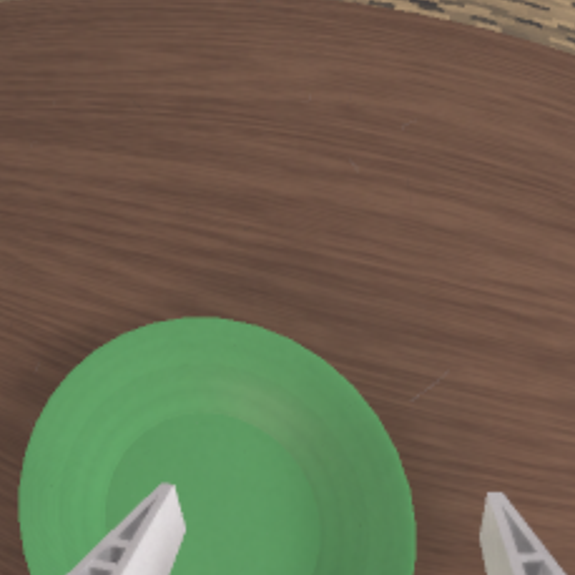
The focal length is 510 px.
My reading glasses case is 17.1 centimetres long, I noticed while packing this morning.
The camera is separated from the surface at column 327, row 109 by 26.7 centimetres.
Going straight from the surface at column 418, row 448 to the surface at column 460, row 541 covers 4.7 centimetres.
